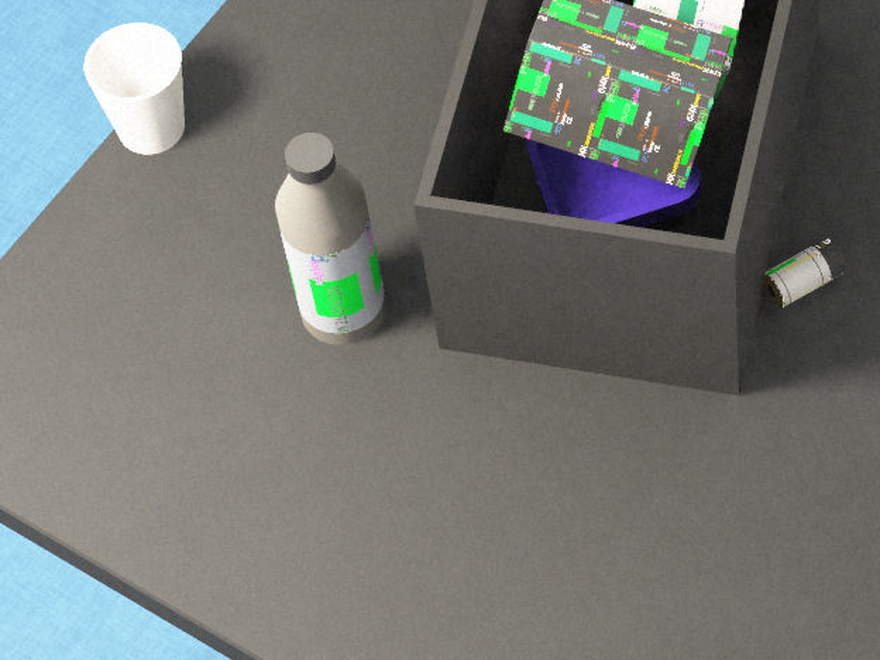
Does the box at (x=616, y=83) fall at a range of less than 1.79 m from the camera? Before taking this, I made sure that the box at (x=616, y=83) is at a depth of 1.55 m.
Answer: yes
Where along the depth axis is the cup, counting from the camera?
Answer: 1.73 m
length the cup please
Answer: 0.07 m
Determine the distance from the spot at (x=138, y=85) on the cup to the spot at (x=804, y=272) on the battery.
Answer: 0.38 m
